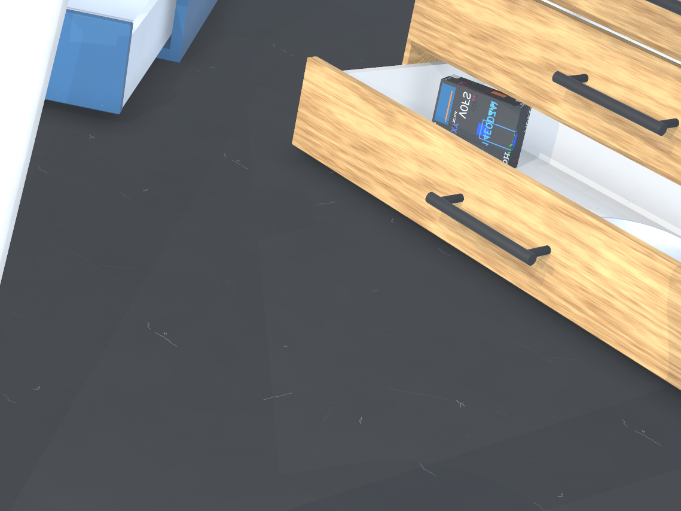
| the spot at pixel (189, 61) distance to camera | 1822 mm |
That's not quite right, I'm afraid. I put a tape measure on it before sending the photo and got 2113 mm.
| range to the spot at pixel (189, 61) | 2113 mm |
